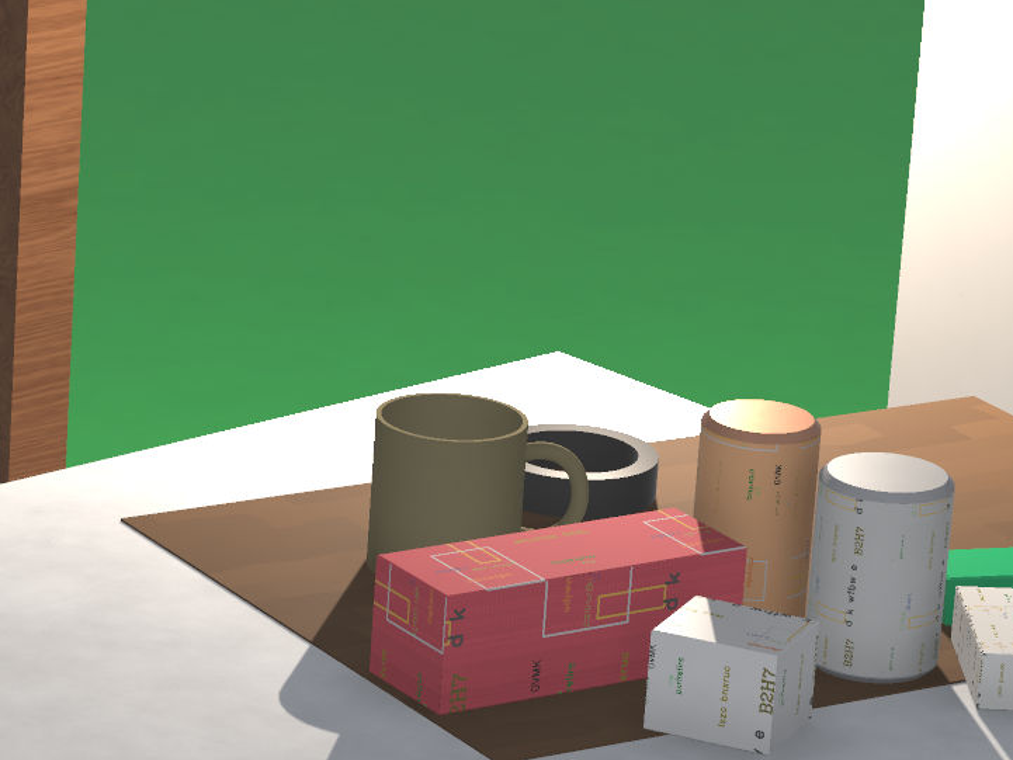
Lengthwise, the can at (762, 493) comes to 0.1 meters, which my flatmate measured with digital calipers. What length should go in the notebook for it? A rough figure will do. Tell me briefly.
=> From what you told me, 0.1 meters.
